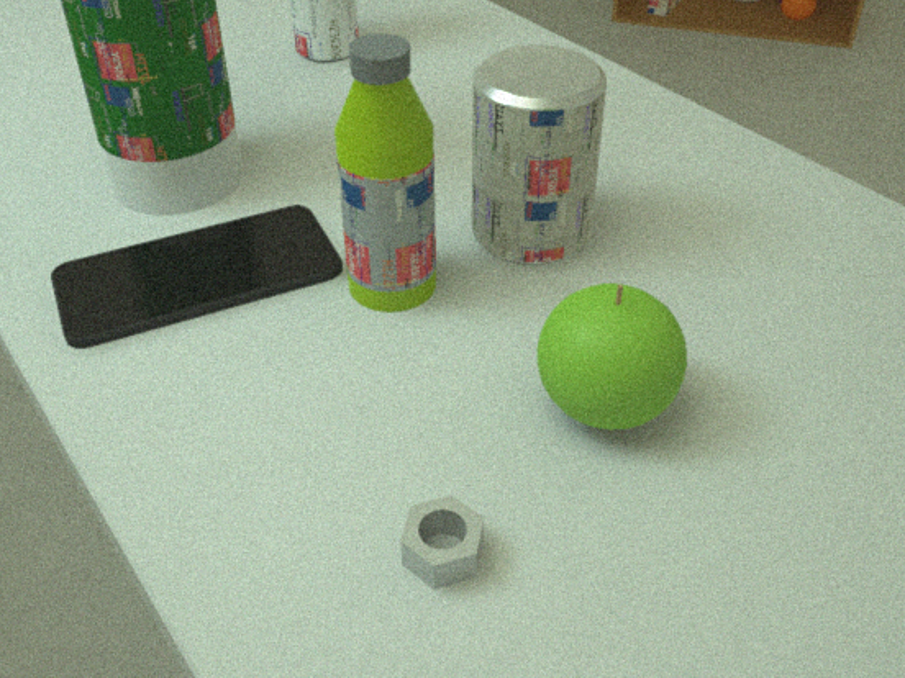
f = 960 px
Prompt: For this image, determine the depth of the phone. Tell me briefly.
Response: I'd say 55.8 centimetres.

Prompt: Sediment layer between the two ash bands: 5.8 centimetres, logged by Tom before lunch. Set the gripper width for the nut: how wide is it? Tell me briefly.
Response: 3.4 centimetres wide.

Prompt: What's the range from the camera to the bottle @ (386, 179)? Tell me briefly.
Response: 48.8 centimetres, roughly.

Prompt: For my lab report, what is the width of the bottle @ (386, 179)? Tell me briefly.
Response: roughly 4.9 centimetres

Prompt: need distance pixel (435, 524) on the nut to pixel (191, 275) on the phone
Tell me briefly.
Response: Looks like 22.7 centimetres.

